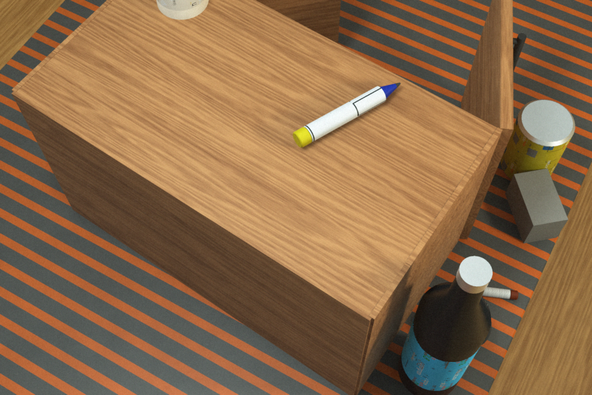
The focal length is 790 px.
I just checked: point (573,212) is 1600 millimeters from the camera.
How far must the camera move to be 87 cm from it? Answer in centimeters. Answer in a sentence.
That comes to 73 cm.
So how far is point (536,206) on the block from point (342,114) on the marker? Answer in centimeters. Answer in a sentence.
It comes to 29.4 cm.
